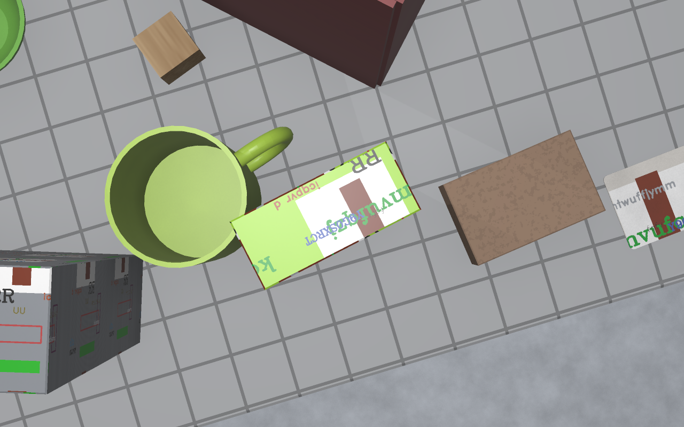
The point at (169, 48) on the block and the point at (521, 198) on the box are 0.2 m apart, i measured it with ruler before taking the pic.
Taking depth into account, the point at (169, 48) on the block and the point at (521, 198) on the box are 0.2 m apart.
